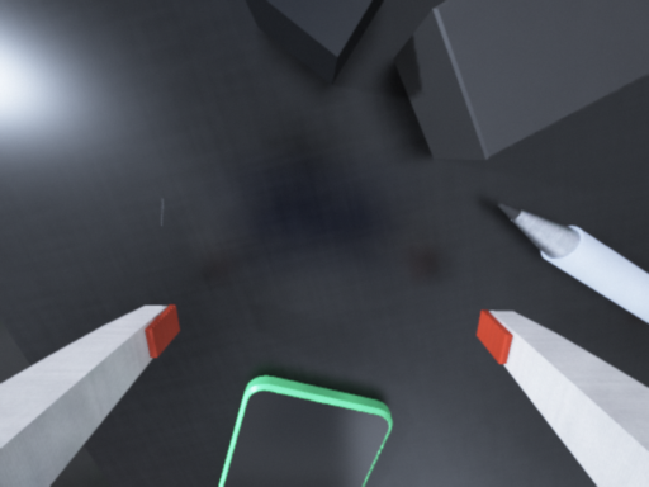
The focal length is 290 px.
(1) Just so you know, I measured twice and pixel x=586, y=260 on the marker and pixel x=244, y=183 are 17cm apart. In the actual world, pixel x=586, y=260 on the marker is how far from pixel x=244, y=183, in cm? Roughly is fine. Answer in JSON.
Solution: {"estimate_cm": 17}
